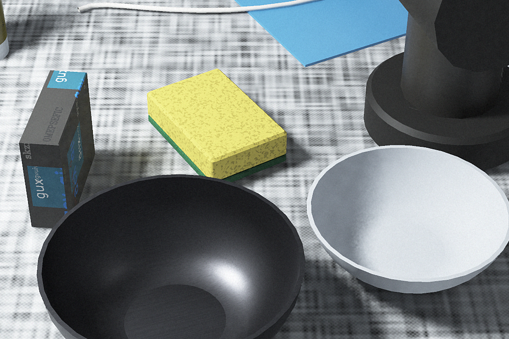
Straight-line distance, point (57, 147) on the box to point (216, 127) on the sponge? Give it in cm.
~14.3 centimetres
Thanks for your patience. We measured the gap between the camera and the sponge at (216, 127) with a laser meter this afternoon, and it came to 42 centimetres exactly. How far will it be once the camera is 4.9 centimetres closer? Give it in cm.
37.1 centimetres
